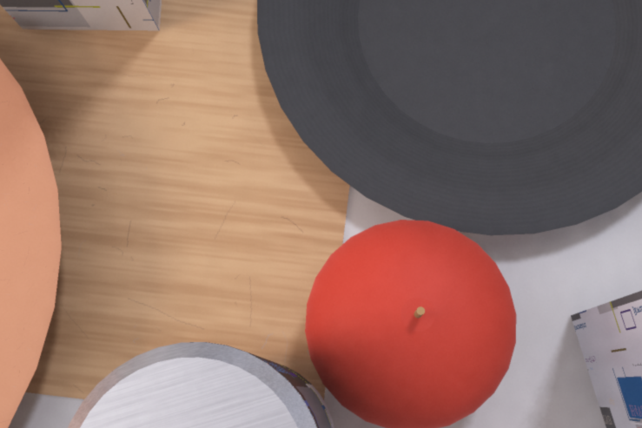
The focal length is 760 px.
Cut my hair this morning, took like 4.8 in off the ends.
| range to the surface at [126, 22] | 13.2 in |
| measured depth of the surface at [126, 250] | 12.6 in |
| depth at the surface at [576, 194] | 11.9 in |
